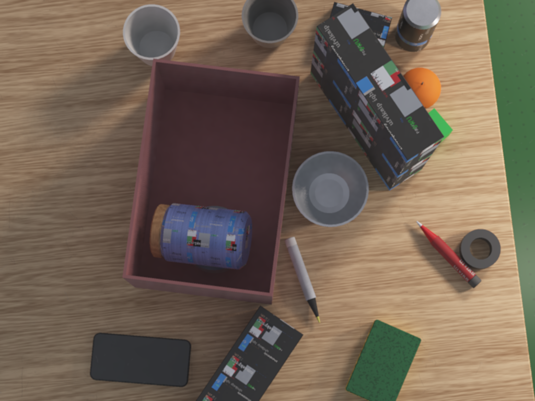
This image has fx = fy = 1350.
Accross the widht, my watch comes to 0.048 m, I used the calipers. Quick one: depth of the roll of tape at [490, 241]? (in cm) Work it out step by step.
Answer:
True span ≈ 5.9 cm
Edges: (465, 263), (494, 234)
Span in the image = sqrt((494 - 465)^2 + (263 - 234)^2) = 41 px
Distance = focal length * true span / span in the image = 1350 * 5.9 / 41 = 194.3 cm
